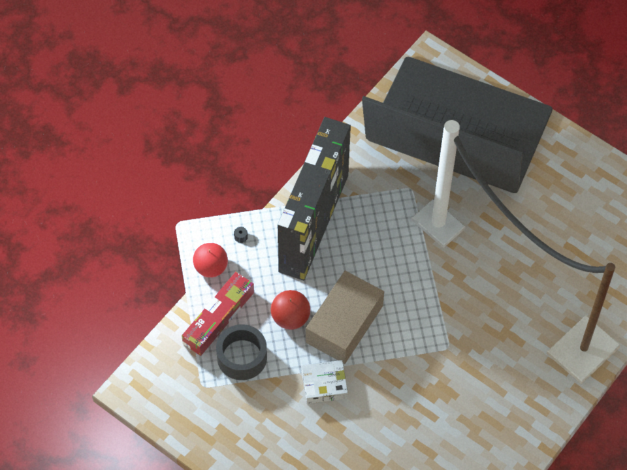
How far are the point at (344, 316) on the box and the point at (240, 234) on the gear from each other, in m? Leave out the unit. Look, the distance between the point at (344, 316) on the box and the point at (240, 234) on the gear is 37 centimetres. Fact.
0.37
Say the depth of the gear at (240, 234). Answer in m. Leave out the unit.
4.44
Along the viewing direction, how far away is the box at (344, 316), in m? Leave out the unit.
4.26
